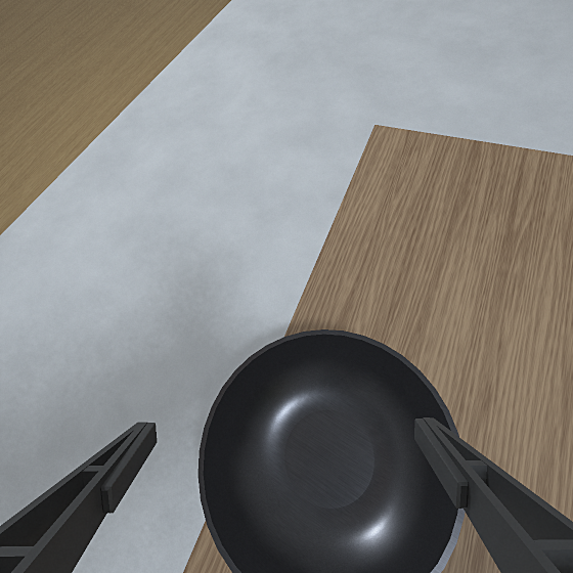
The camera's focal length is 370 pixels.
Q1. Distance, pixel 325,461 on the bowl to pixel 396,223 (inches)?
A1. 7.3

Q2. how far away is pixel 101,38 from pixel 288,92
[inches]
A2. 100.9

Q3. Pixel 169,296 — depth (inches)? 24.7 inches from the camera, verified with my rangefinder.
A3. 24.7

